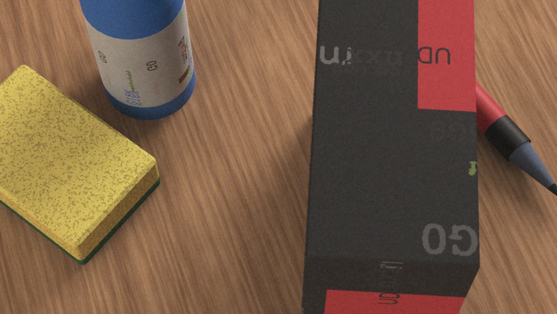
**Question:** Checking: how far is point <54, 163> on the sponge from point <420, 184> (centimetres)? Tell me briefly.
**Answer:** It comes to 25.5 cm.

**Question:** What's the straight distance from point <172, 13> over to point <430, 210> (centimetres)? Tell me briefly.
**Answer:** 21.5 cm

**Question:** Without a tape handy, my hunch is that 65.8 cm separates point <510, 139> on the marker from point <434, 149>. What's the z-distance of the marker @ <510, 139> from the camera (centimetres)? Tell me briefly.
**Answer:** About 58.7 cm from the camera.

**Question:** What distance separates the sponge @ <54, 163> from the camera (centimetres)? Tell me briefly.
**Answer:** Close to 56.8 cm.

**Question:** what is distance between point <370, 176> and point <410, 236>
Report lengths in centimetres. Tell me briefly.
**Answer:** Estimated: 2.7 cm.

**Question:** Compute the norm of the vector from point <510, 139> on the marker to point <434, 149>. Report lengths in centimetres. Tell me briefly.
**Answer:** Roughly 21.4 cm.

